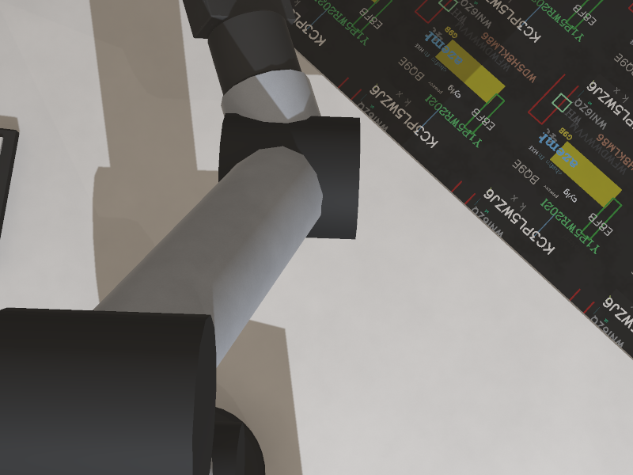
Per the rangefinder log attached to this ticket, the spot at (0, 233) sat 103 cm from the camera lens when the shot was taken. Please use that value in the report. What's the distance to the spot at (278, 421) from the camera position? 100 cm
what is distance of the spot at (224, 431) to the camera 79 cm
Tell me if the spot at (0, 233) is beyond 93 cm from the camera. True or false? True
